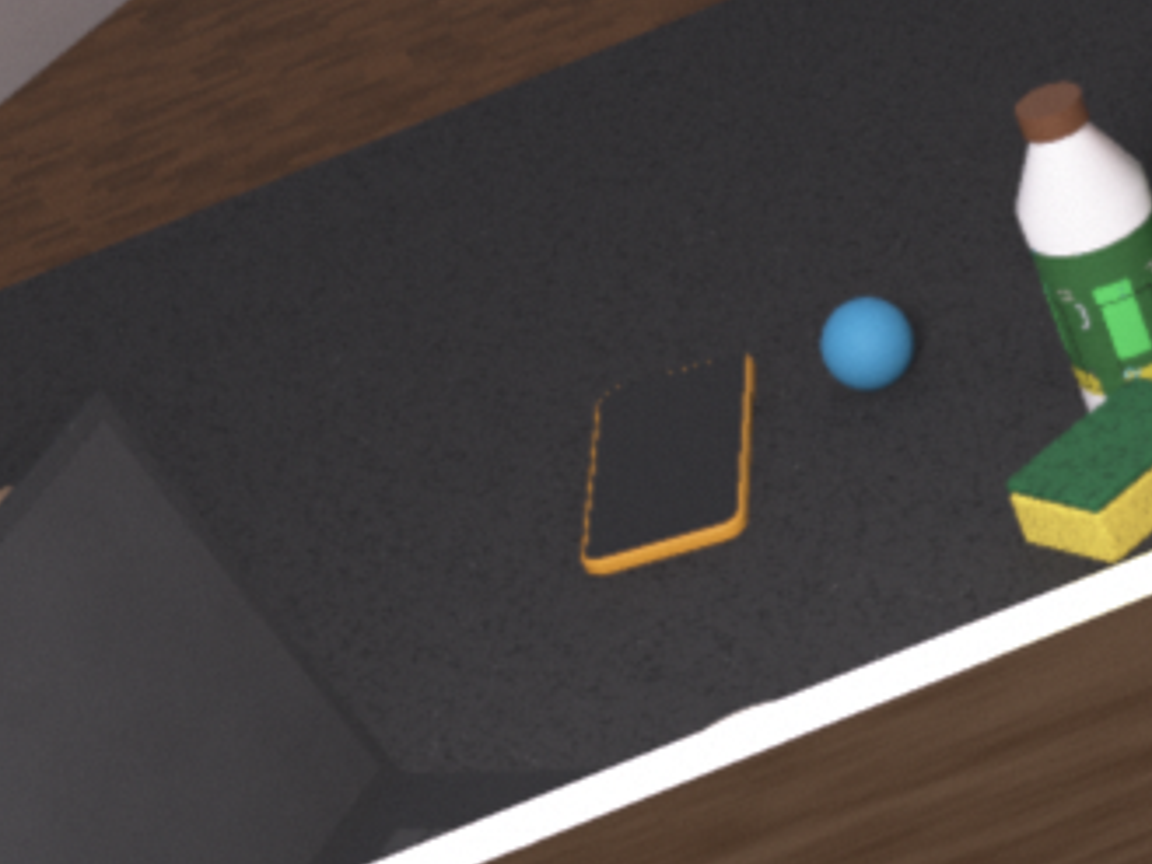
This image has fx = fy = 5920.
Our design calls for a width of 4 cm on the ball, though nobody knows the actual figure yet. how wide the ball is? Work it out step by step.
Depth ≈ 271.4 cm
Edges: (824, 344), (912, 344)
Span in the image = 912 − 824 = 88 px
Actual span = depth × span in the image / focal length = 271.4 × 88 / 5920 = 4.0 cm
